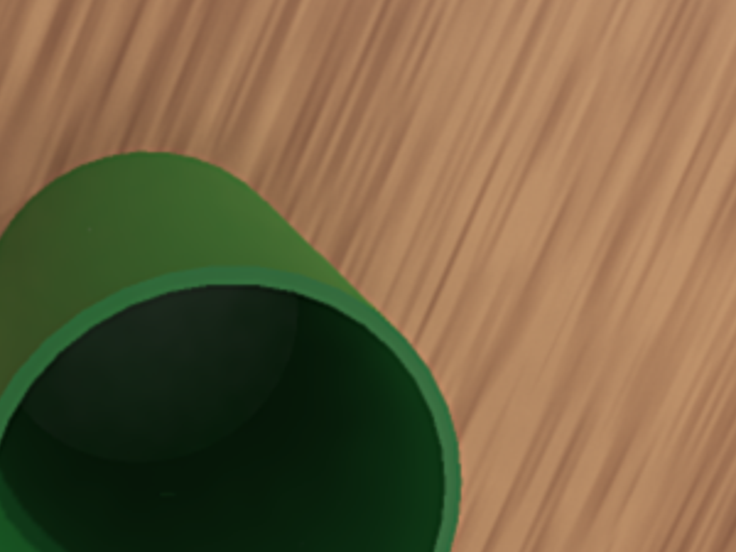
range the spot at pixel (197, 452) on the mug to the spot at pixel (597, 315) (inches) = 4.5
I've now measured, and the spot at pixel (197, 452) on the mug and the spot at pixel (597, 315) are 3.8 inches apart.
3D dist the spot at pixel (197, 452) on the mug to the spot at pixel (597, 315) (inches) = 3.8
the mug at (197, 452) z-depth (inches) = 10.7
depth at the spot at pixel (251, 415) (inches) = 10.7
